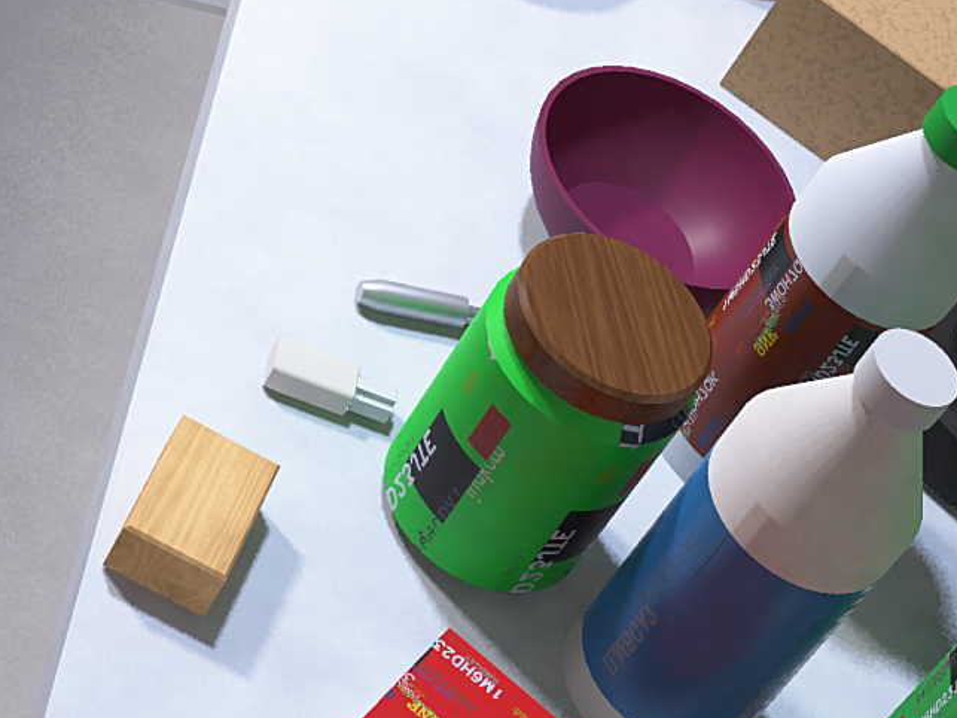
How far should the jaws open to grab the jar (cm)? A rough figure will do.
7
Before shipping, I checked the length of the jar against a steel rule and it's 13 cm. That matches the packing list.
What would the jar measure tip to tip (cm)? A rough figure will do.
13
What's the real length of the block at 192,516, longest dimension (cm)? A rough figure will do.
6
